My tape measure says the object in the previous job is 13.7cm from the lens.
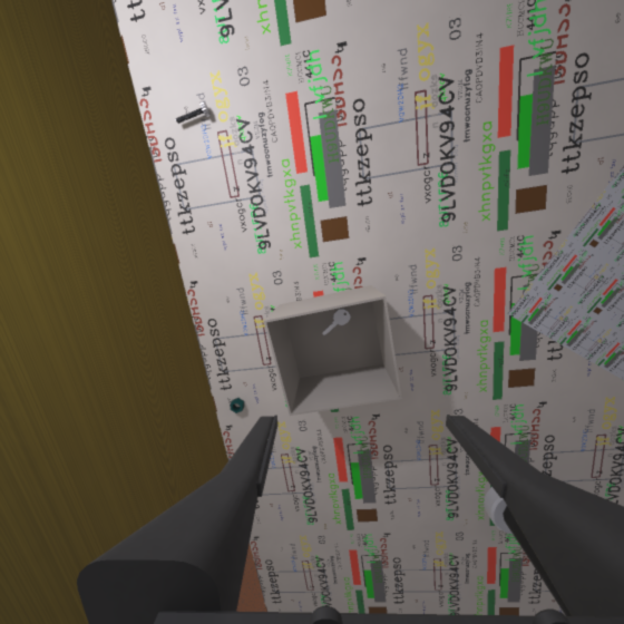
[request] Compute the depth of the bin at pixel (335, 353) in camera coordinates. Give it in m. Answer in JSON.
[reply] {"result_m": 0.352}
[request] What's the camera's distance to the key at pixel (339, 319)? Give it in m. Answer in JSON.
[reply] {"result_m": 0.337}
